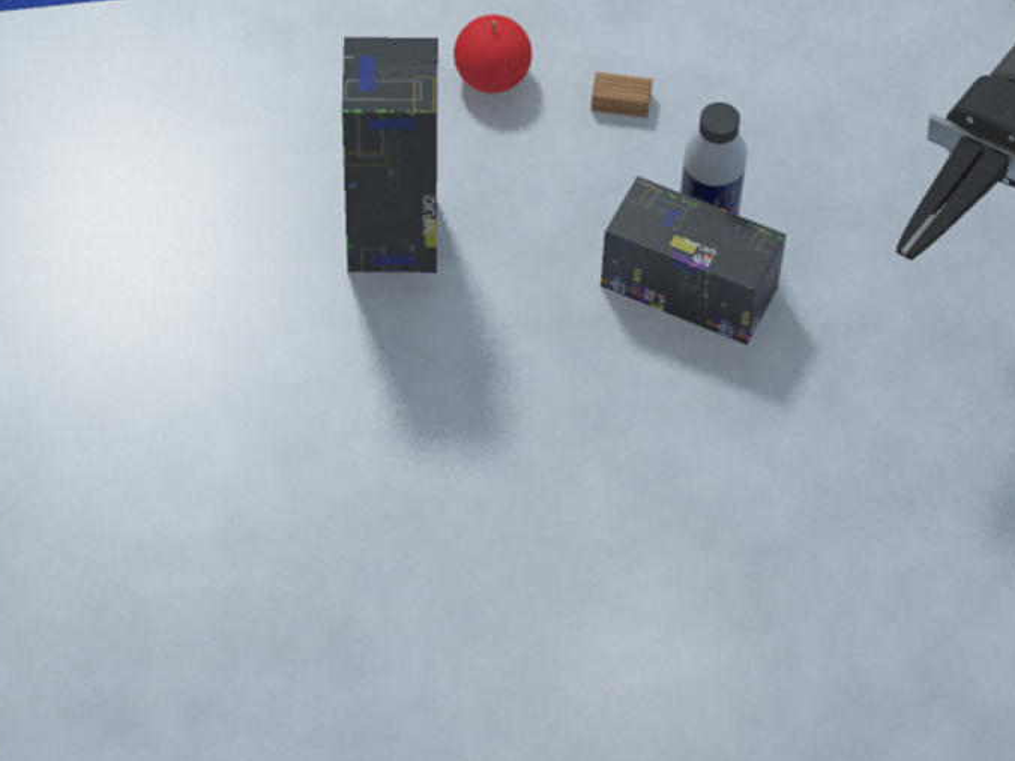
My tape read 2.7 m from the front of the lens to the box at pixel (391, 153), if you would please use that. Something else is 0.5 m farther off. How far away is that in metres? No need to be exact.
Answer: That would be 3.2 m.
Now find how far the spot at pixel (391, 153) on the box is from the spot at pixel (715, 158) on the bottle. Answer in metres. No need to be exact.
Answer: 0.3 m
